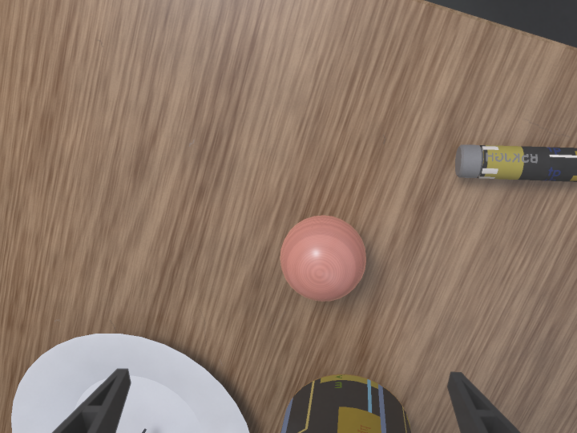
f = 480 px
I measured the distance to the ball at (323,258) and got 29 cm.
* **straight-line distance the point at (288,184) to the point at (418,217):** 9 cm
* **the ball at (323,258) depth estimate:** 29 cm
